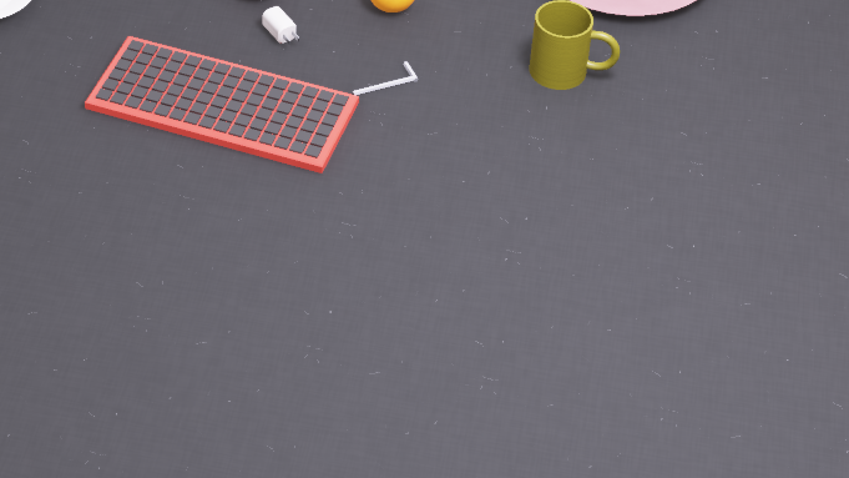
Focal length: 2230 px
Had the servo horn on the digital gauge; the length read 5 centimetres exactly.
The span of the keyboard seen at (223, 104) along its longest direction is 30 centimetres.
